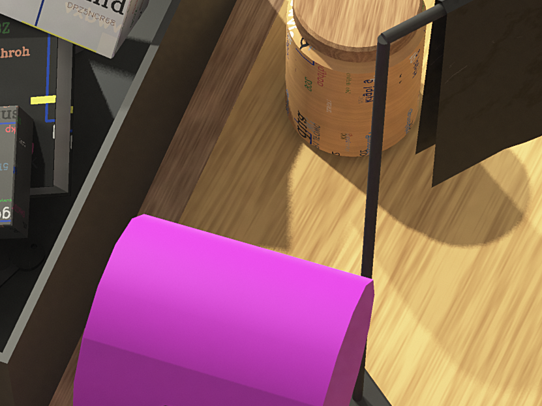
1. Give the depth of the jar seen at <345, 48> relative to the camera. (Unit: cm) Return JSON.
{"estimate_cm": 151.6}
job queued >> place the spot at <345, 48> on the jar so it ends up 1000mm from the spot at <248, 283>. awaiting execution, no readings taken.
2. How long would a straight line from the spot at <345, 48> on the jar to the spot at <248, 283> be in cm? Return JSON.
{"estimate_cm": 46.3}
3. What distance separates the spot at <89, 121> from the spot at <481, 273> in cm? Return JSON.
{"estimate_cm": 26.9}
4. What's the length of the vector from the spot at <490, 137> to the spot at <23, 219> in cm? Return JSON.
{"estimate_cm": 31.2}
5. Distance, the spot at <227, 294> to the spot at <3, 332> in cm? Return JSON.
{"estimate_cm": 49.7}
